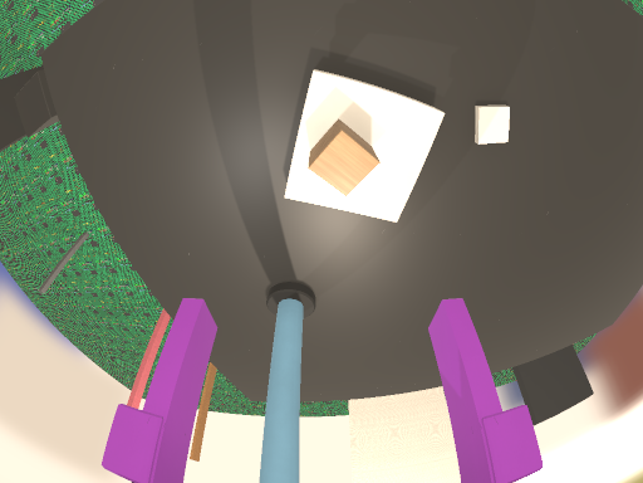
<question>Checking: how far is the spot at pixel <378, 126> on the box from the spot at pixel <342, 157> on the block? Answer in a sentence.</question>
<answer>A string stretched from the spot at pixel <378, 126> on the box to the spot at pixel <342, 157> on the block would measure 2.6 inches.</answer>
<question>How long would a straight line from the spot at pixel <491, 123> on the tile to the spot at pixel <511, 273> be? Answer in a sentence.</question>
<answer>From the spot at pixel <491, 123> on the tile to the spot at pixel <511, 273> it is 13.2 inches.</answer>
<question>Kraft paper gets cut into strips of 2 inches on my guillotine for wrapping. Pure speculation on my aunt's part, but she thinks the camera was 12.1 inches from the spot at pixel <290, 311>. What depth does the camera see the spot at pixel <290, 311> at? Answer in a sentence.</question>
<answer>The camera sees the spot at pixel <290, 311> at a depth of 17.3 inches.</answer>
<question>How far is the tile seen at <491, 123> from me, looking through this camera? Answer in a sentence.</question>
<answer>The camera is separated from the tile seen at <491, 123> by 10.9 inches.</answer>
